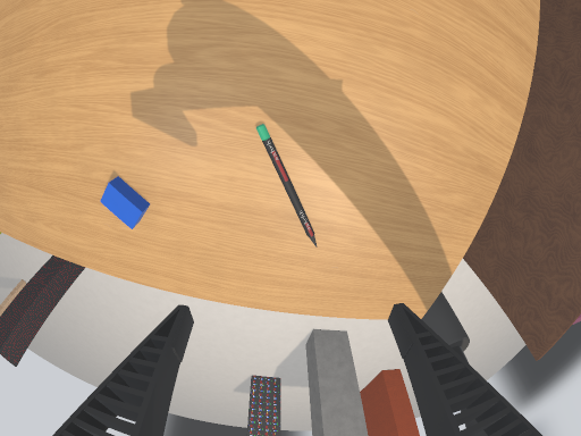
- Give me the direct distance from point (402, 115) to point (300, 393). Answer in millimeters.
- Approximately 2863 millimetres.
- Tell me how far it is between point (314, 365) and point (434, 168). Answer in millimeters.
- Approximately 1564 millimetres.
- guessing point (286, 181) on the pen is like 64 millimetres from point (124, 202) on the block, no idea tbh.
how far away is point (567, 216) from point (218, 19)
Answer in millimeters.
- Approximately 601 millimetres.
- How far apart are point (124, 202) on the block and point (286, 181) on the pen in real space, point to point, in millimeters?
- Approximately 155 millimetres.
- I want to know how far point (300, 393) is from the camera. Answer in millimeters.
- Approximately 2253 millimetres.
